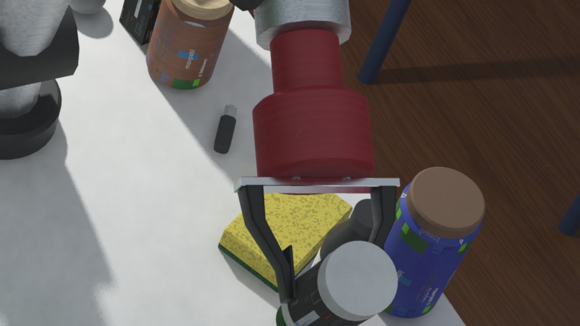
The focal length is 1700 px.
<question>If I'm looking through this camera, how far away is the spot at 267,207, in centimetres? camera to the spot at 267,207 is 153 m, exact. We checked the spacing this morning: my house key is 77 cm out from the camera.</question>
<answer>I think there's been a mix-up: it looks like 153 cm, not 153 m.</answer>
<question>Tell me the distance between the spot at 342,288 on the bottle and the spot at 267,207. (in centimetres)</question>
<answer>53 cm</answer>
